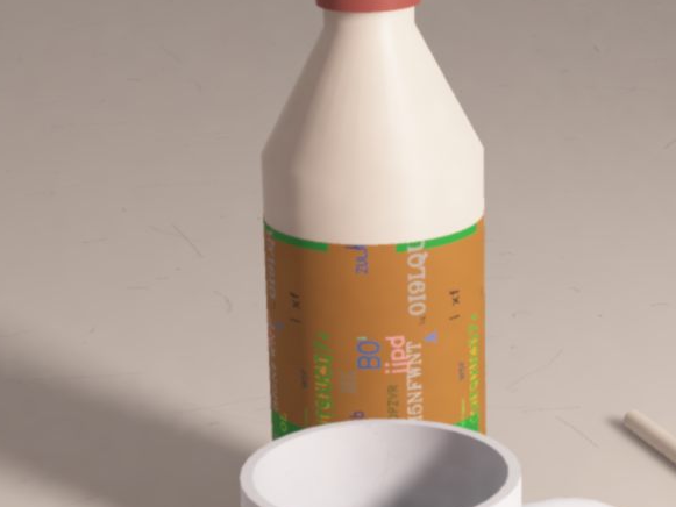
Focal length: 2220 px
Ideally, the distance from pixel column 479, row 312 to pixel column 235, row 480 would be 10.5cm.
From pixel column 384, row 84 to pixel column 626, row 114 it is 60.2cm.
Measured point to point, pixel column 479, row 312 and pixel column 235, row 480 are 13.6cm apart.
